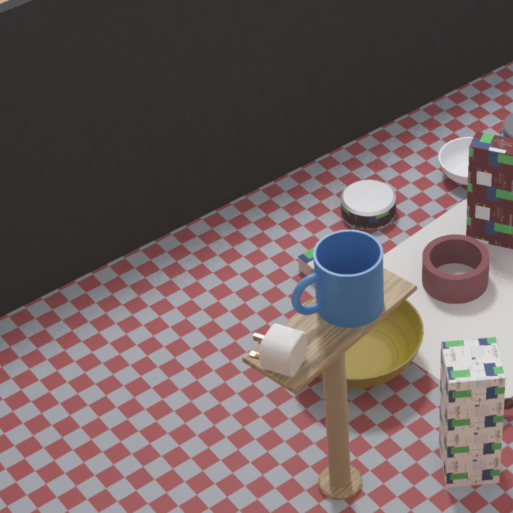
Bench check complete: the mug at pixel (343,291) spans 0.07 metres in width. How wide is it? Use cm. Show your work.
True size ~ 7.0 cm (from the question)
Answer: 7.0 cm
